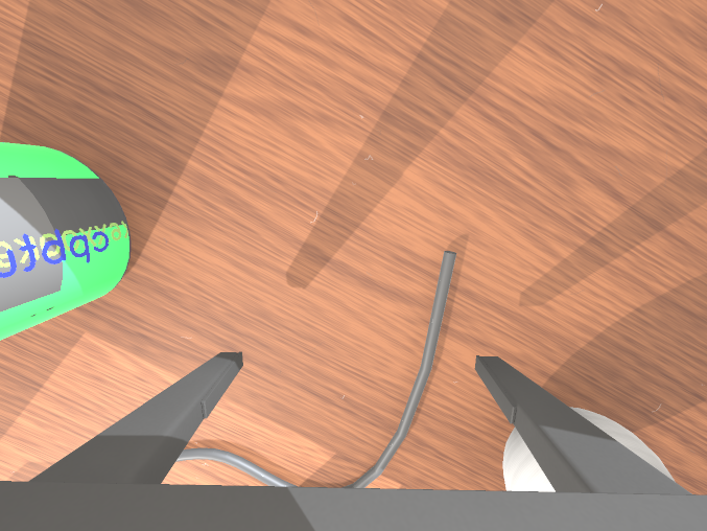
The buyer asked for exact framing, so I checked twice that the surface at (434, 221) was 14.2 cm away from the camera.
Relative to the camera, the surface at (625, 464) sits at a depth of 8 cm.
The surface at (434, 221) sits 14.2 cm from the camera.
